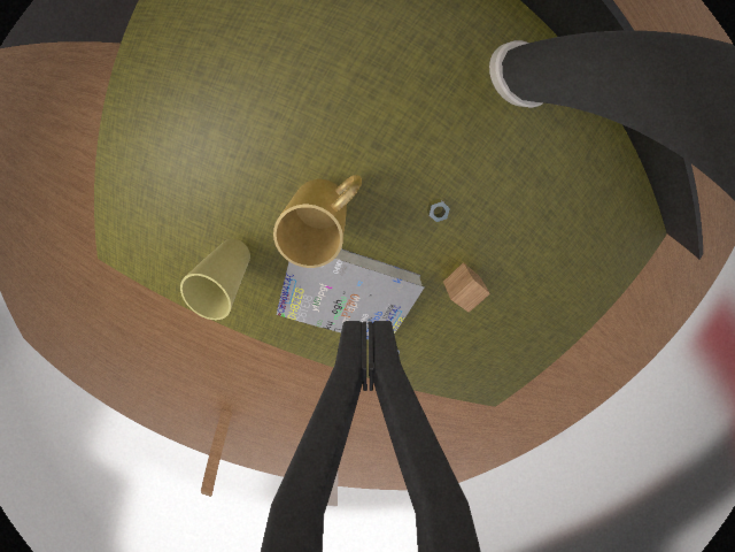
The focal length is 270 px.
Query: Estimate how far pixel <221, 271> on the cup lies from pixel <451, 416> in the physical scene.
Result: 235 cm.
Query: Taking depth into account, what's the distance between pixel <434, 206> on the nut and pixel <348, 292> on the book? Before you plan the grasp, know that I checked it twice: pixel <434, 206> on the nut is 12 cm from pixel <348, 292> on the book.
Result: 12 cm.
